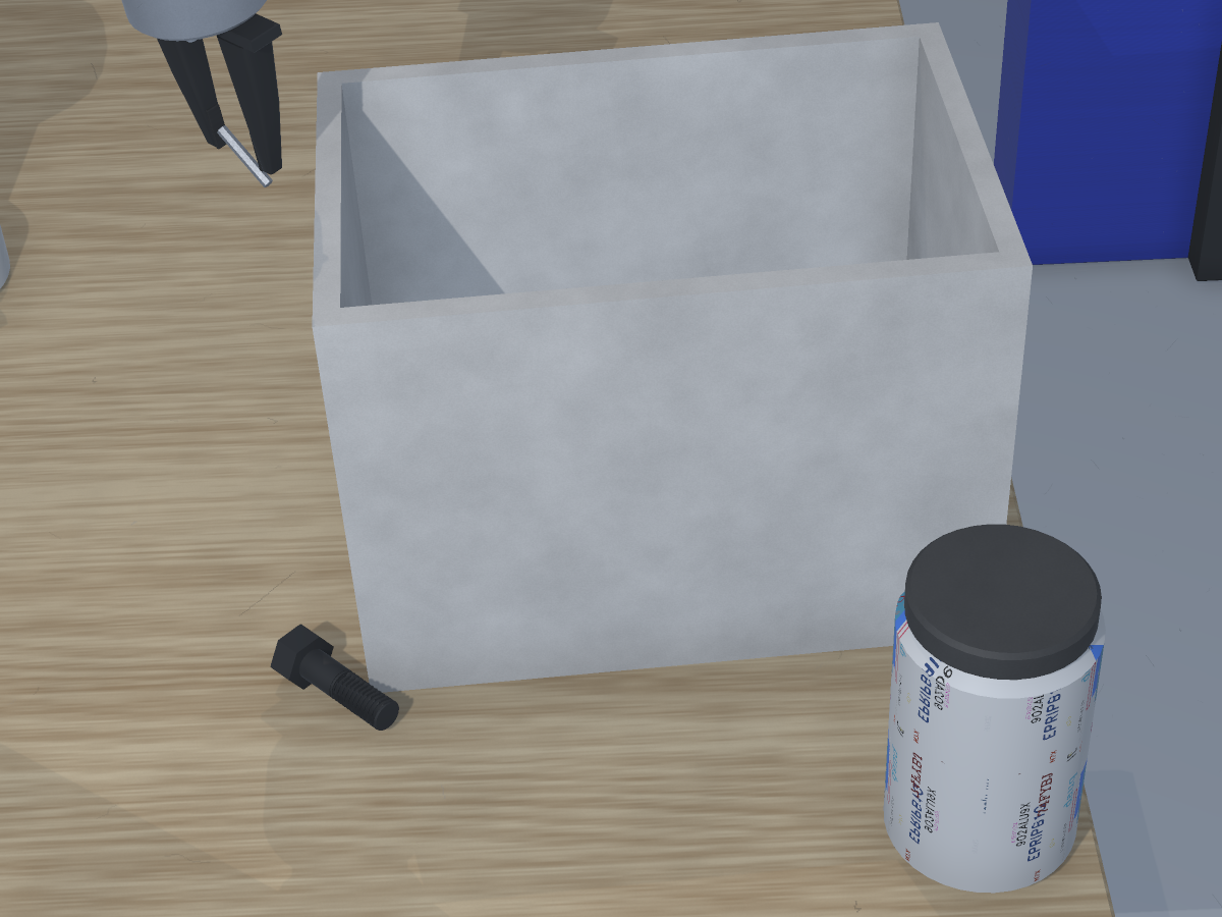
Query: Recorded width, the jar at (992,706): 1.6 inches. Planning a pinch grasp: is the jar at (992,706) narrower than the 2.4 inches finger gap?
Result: Yes.
